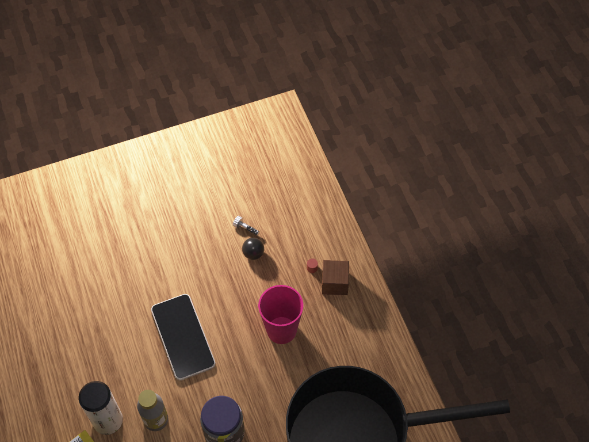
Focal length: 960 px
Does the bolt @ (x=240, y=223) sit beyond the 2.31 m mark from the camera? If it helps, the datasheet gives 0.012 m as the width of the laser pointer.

no

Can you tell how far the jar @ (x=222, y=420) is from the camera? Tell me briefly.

The jar @ (x=222, y=420) has a depth from the camera of 1.59 m.

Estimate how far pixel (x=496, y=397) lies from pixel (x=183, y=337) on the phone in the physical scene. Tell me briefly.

From pixel (x=183, y=337) on the phone to pixel (x=496, y=397) it is 1.07 m.

